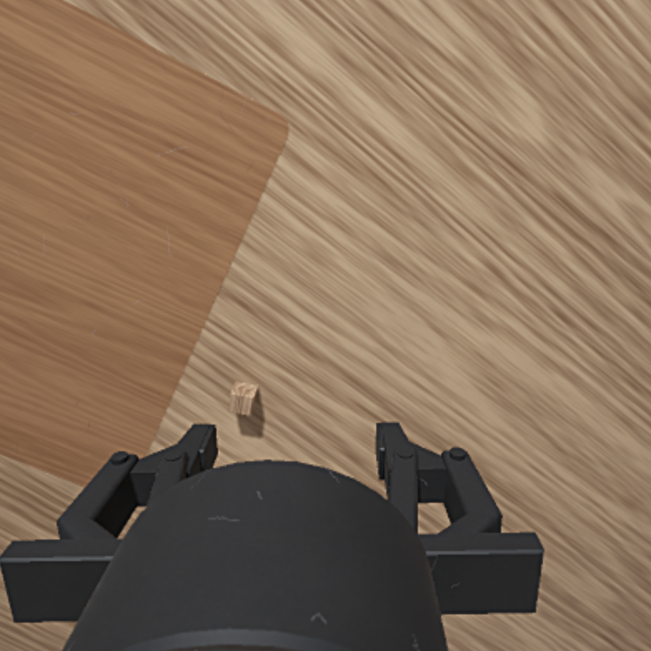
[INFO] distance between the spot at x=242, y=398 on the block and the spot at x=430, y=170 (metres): 0.216
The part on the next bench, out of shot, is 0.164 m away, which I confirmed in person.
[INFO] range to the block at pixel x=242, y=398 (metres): 0.382
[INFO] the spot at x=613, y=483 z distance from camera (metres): 0.415
